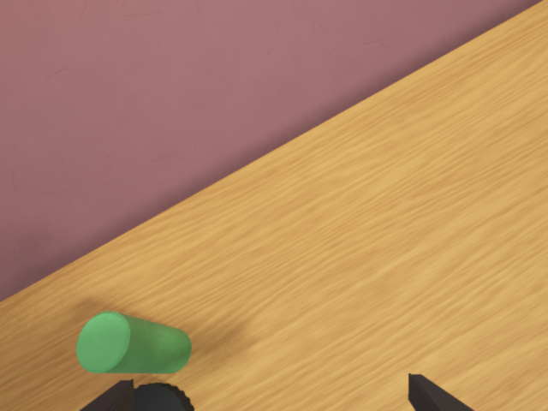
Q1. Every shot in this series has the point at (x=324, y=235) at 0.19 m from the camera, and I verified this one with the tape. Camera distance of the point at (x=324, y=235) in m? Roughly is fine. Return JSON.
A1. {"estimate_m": 0.19}

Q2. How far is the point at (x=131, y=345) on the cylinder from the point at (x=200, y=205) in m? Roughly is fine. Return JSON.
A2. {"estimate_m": 0.1}

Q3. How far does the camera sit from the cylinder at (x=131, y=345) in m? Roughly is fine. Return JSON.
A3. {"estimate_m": 0.13}

